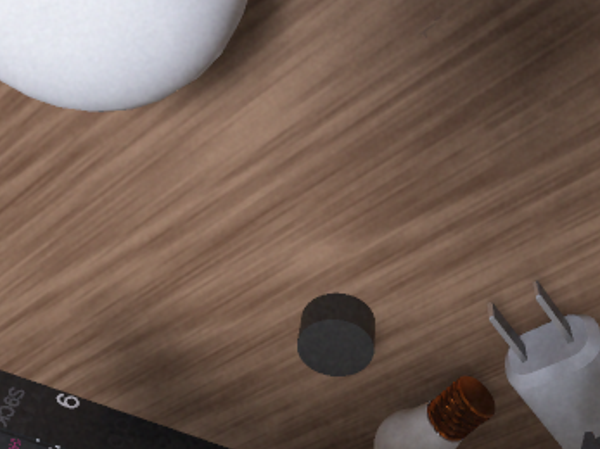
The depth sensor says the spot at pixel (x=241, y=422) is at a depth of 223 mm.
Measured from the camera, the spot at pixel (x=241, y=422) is 223 mm away.
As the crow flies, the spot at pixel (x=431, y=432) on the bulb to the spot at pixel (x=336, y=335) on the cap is 37 mm.
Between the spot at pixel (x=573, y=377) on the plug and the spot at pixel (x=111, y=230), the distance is 115 mm.
